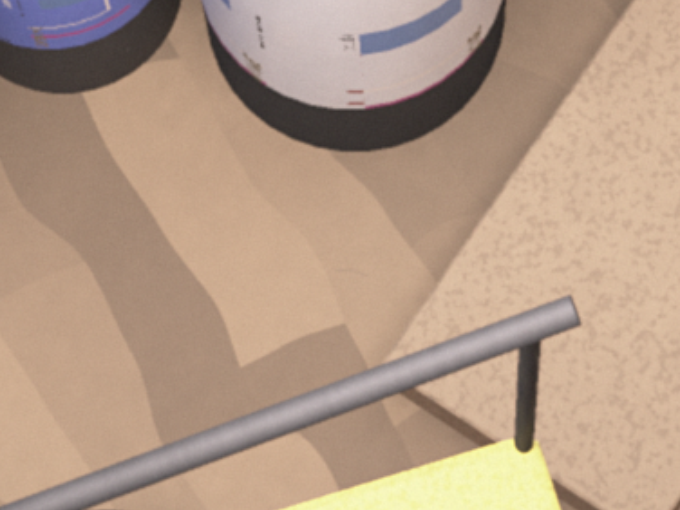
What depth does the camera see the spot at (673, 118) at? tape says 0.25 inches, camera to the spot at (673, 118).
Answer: I think there's been a mix-up: it looks like 43 inches, not 0.25 inches.
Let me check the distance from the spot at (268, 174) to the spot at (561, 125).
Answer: 3 inches.
